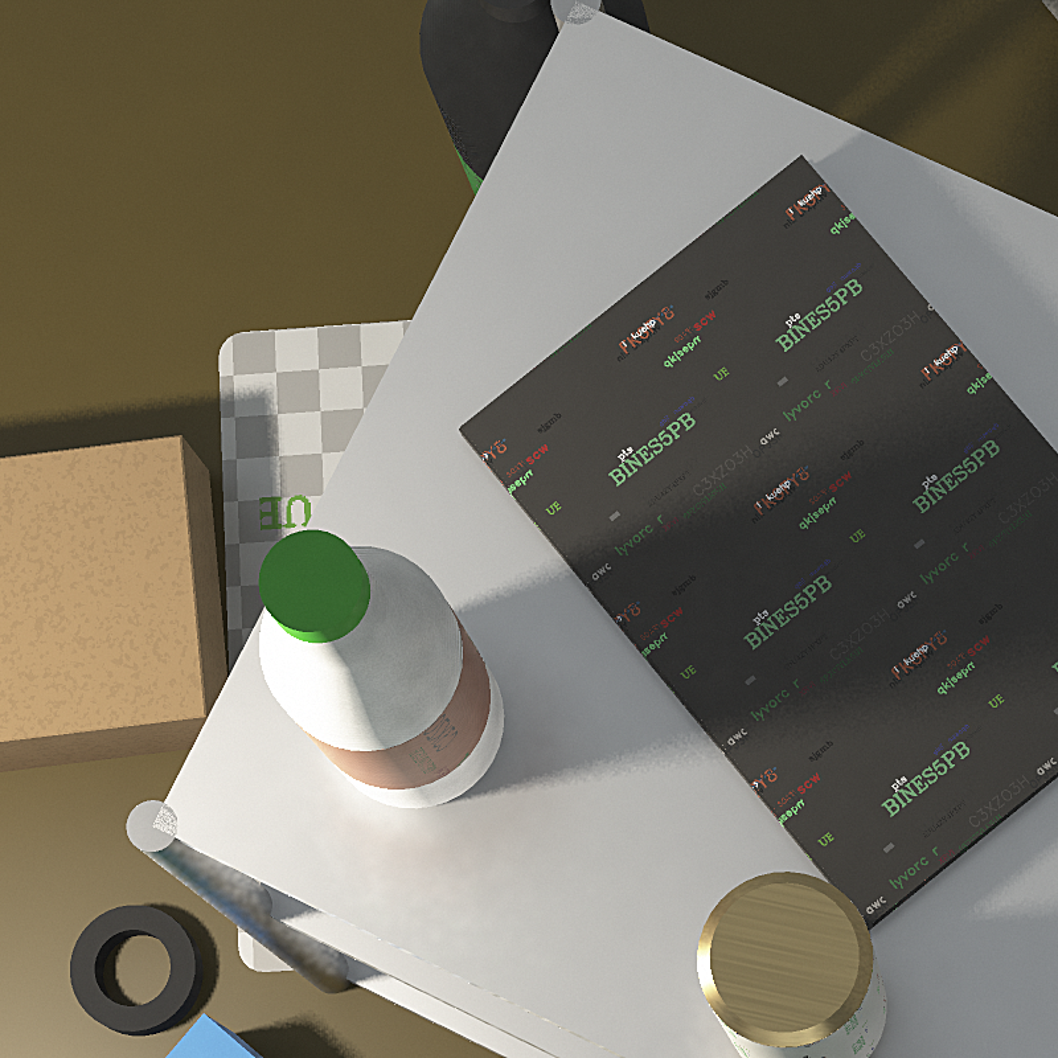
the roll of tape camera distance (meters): 1.97
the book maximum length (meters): 0.22
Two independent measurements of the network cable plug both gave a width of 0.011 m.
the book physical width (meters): 0.15
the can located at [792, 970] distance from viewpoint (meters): 1.42
